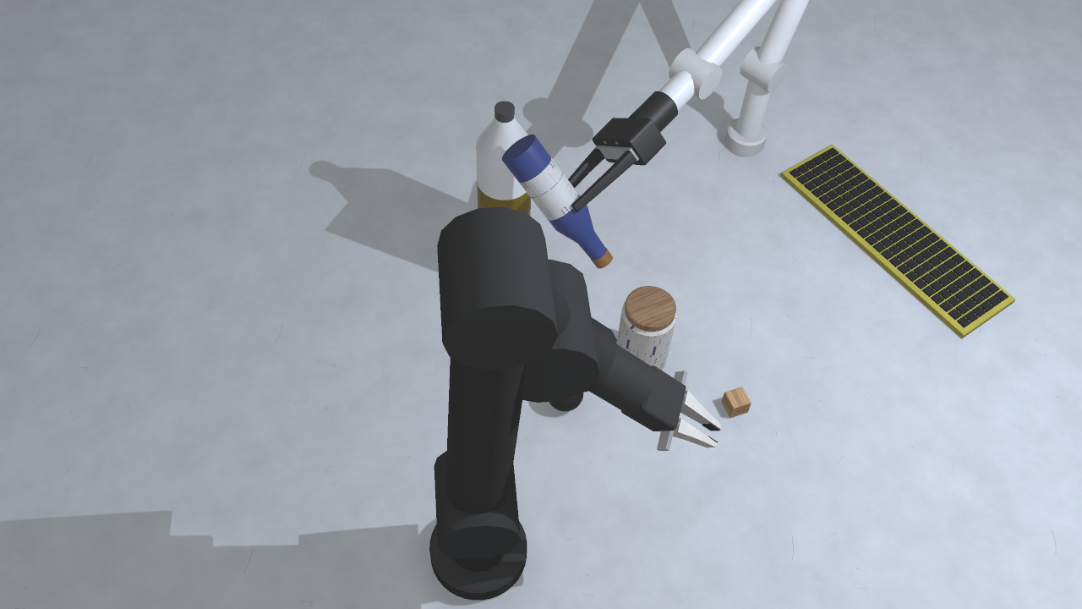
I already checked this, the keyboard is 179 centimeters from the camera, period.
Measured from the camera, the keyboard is 179 centimeters away.
